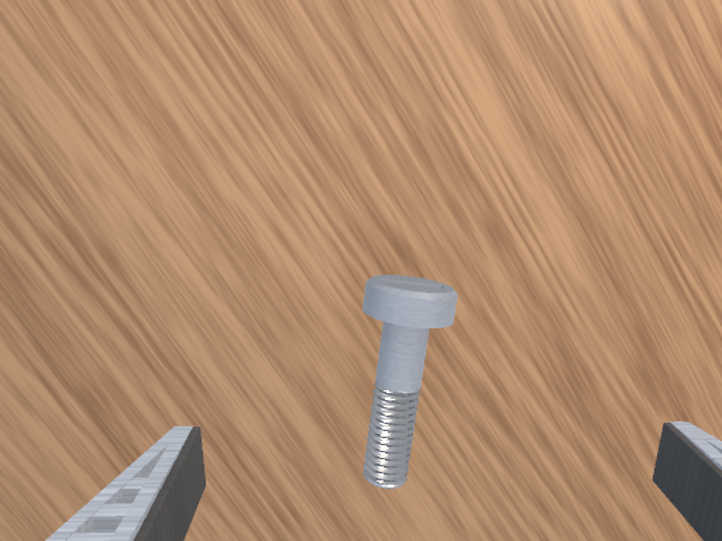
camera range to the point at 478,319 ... 137 millimeters
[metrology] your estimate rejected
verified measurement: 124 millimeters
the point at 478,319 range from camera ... 124 millimeters
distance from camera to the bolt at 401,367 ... 109 millimeters
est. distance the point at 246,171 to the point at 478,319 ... 67 millimeters
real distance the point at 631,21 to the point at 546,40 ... 20 millimeters
